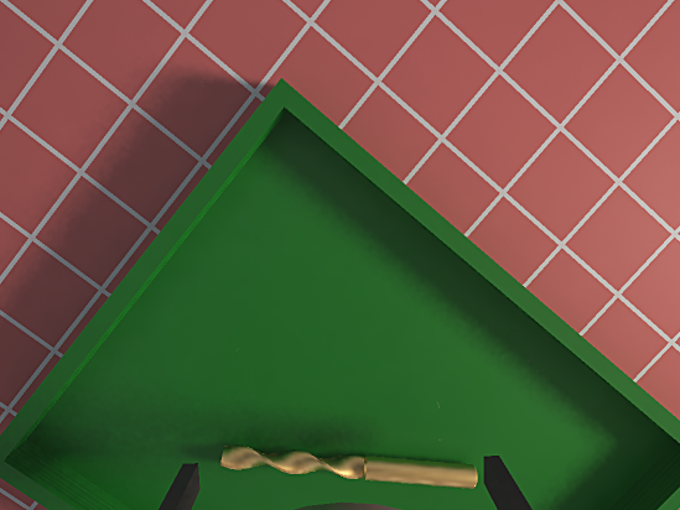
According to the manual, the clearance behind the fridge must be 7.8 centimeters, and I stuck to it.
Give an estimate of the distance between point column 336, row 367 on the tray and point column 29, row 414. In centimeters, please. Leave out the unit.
9.9
